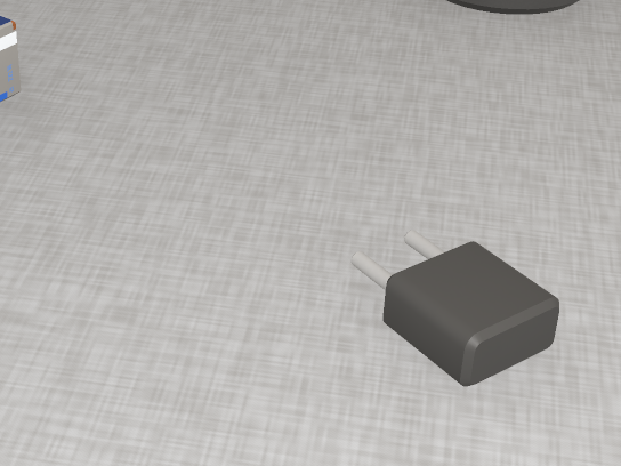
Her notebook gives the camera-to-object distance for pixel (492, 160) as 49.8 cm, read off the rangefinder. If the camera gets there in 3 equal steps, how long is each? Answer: 16.6 cm
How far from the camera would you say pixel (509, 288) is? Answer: about 39.6 cm
